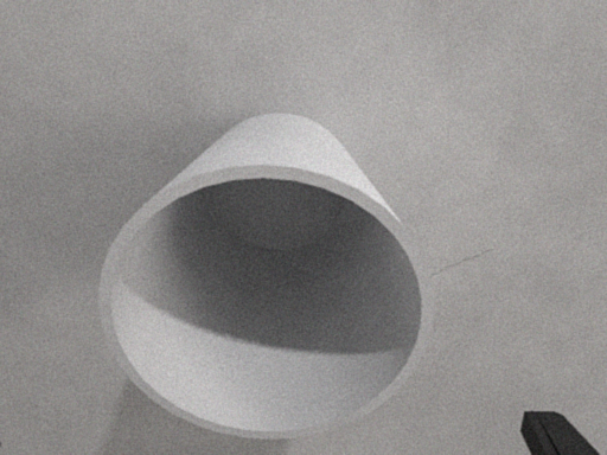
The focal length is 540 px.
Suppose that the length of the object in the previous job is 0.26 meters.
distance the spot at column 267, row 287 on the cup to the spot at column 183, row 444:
0.12 meters
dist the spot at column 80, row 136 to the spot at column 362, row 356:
0.13 meters
